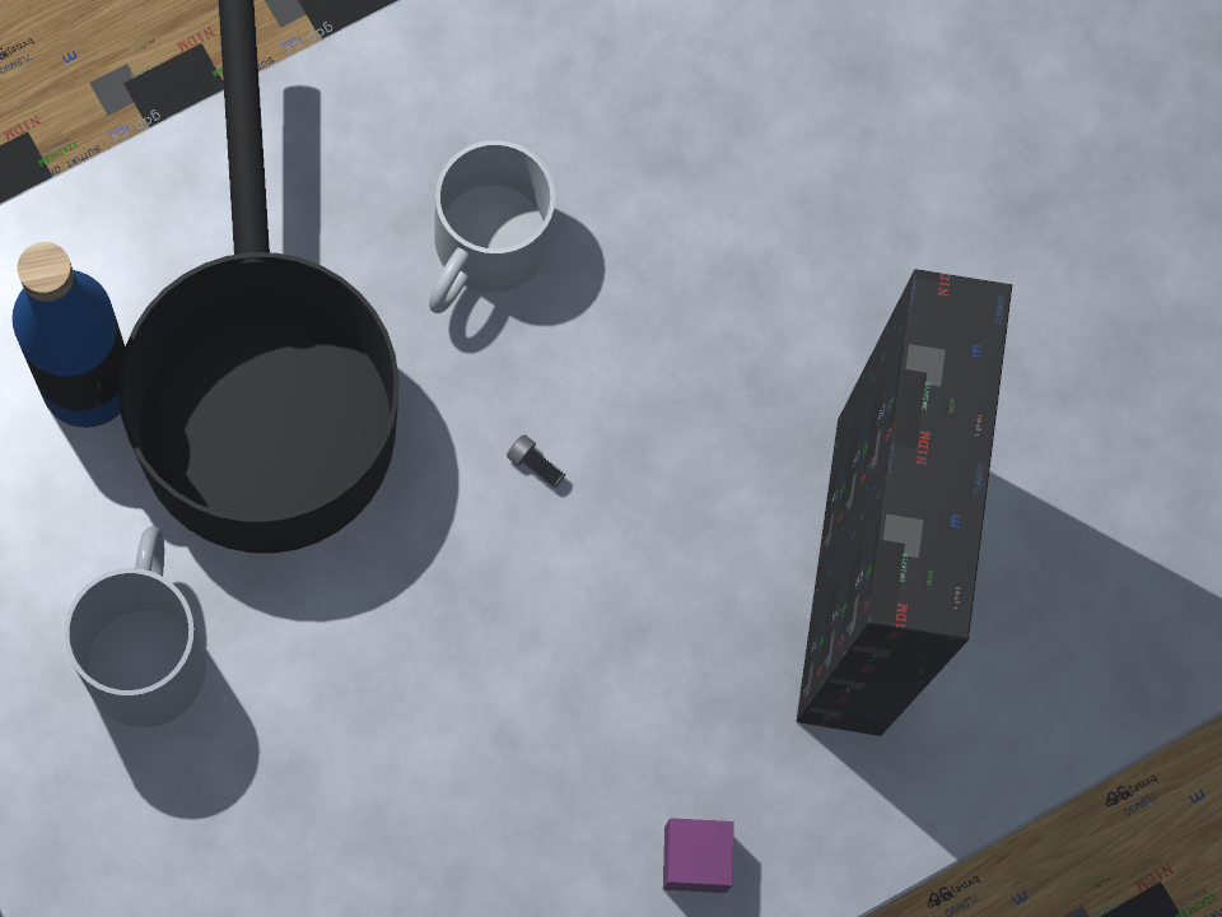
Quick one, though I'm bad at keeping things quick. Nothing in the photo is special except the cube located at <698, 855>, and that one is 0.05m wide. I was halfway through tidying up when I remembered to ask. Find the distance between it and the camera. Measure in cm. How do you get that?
True span = 5.0 cm, as given
Edges: (665, 854), (732, 857)
Span in the image = √((732 − 665)² + (857 − 854)²) = 67 px
Focal length ≈ 2980 px
Depth = focal length × true span ÷ span in the image = 2980 × 5.0 ÷ 67 = 222.4 cm
